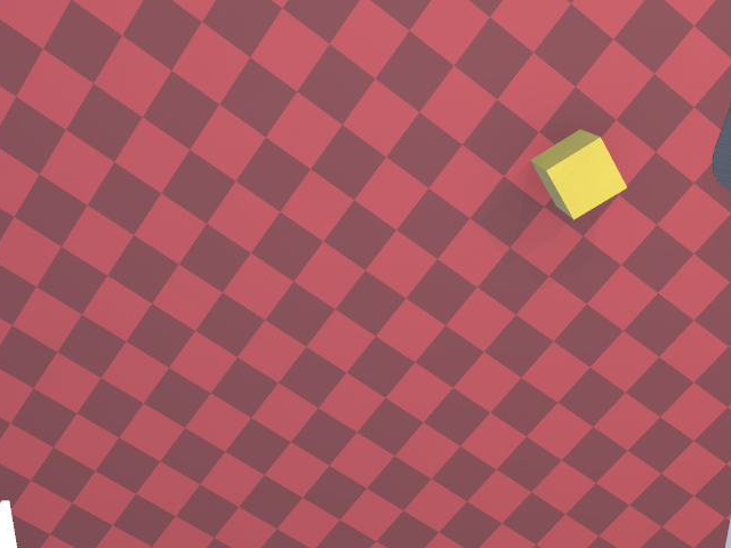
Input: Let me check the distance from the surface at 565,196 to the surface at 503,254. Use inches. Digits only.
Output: 1.7
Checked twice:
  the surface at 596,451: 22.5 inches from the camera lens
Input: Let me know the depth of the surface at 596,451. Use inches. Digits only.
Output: 22.5
